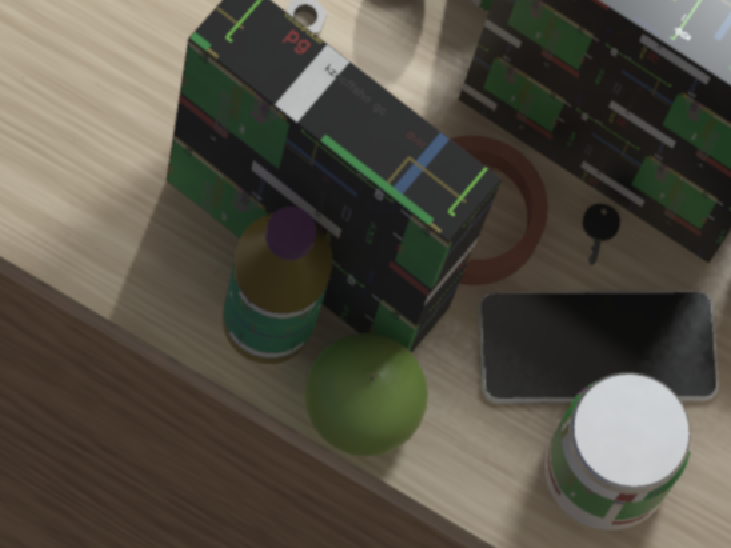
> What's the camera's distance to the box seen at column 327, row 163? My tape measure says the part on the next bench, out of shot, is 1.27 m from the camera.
2.28 m
